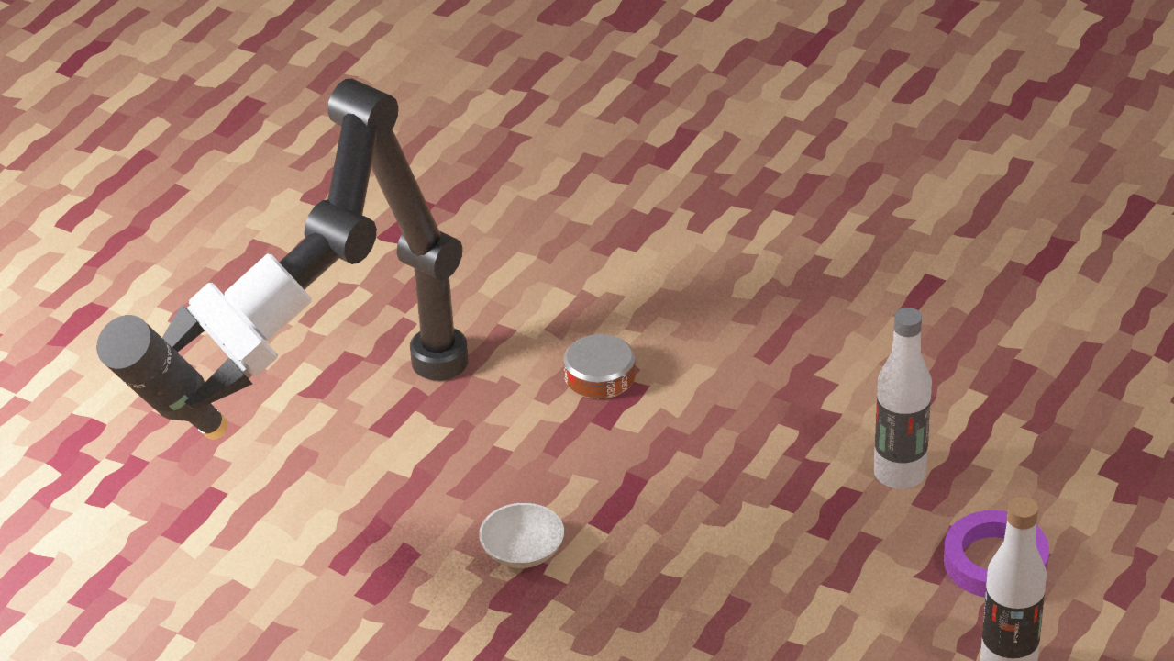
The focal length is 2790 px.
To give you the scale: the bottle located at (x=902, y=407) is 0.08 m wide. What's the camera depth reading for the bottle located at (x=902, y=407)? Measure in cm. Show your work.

True span ≈ 8.0 cm (from the question)
Edges: (876, 396), (930, 399)
Apparent span = √((930 - 876)² + (399 - 396)²) = 54 px
Distance = focal length · true span / apparent span = 2790 · 8.0 / 54 = 413.3 cm
